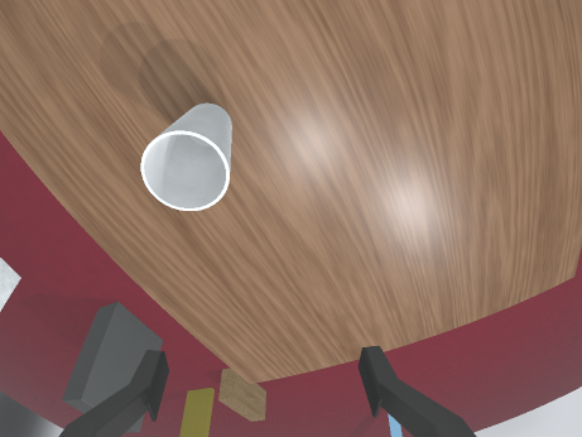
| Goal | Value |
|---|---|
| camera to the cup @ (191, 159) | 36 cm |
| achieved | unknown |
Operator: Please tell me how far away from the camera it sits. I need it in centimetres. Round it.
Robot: 34 cm
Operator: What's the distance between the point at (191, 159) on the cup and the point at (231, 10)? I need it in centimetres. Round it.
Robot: 16 cm
